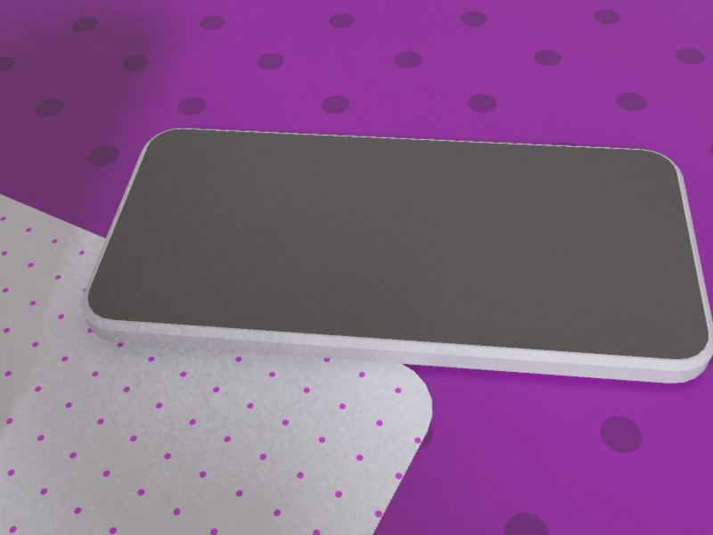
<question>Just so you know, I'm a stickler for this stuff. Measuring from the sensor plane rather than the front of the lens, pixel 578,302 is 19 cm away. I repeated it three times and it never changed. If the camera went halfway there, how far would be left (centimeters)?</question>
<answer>9.5 cm</answer>
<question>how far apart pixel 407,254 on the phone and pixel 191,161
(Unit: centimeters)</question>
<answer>6.8 cm</answer>
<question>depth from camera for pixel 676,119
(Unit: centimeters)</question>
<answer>24.3 cm</answer>
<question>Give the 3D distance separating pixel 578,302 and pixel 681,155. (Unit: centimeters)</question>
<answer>7.1 cm</answer>
